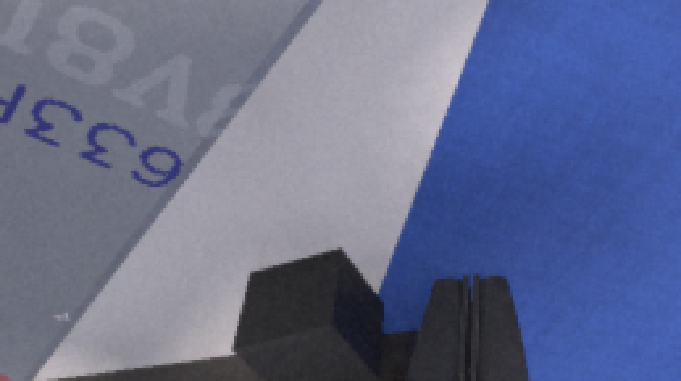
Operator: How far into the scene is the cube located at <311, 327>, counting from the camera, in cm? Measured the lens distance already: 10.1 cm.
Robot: 10.1 cm
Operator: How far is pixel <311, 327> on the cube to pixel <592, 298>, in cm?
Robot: About 4.2 cm
